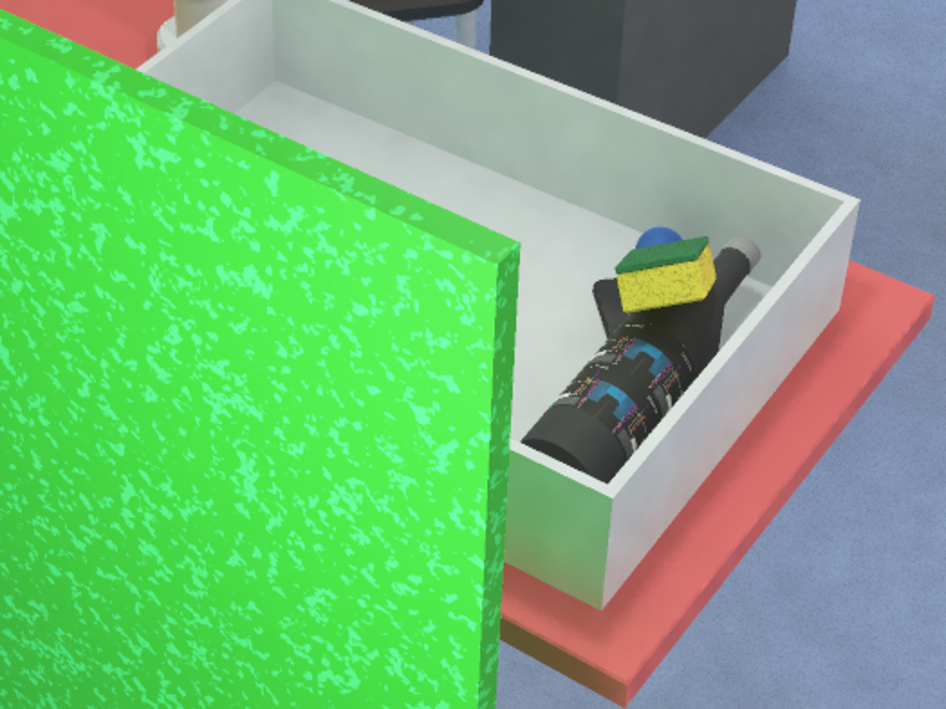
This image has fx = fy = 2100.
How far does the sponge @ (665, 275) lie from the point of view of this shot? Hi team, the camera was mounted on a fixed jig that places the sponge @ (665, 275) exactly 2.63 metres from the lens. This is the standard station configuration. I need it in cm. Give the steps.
Depth: about 263.0 cm (your figure)
Answer: 263.0 cm
